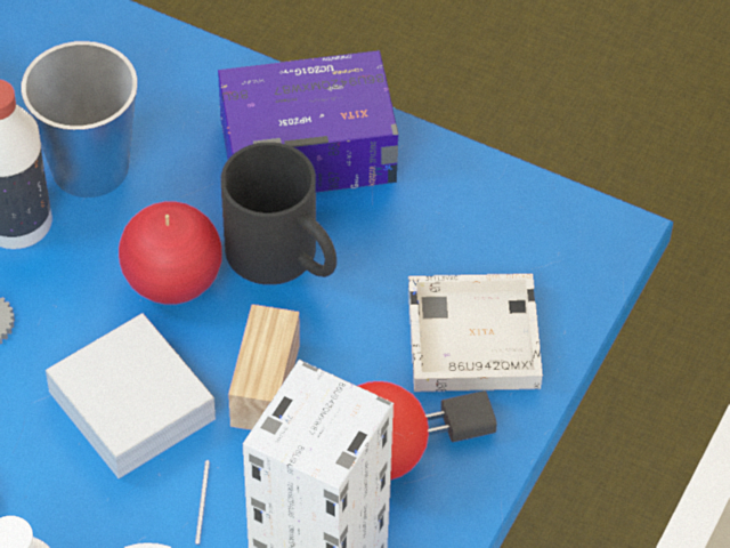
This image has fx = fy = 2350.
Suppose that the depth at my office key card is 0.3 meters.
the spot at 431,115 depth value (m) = 2.74
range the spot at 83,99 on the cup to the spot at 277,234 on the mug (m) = 0.22
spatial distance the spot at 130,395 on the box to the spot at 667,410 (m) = 0.91
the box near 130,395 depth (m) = 1.75
